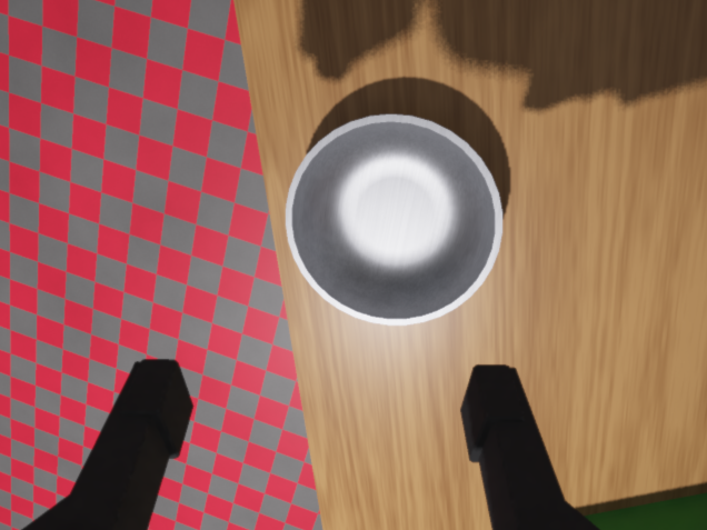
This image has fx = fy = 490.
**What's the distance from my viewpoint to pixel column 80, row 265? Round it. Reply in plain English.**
Roughly 30 cm from the viewpoint.

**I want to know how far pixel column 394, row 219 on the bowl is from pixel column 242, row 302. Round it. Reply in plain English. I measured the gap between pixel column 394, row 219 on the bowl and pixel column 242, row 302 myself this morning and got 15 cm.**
The stated value is 15 cm.

